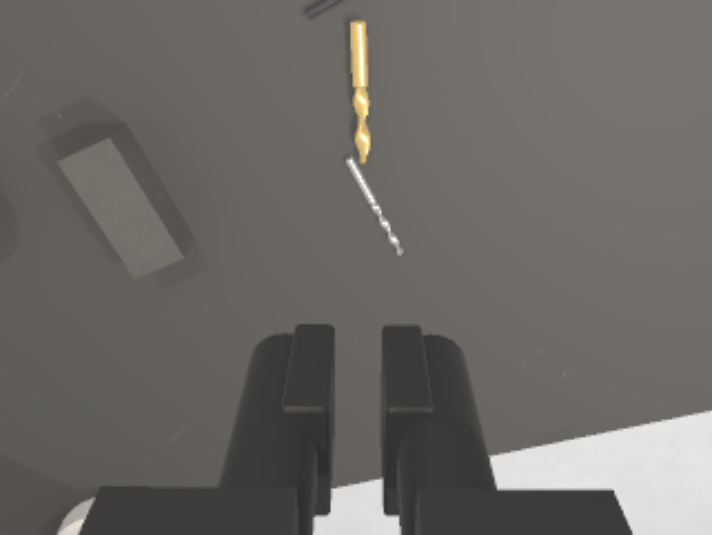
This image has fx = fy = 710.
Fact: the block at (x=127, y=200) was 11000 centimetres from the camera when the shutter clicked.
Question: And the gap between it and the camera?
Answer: That 11000 centimetres doesn't fit this picture. I'd estimate 34.4 centimetres.

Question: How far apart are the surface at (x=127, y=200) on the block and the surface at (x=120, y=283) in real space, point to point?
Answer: 6.8 centimetres

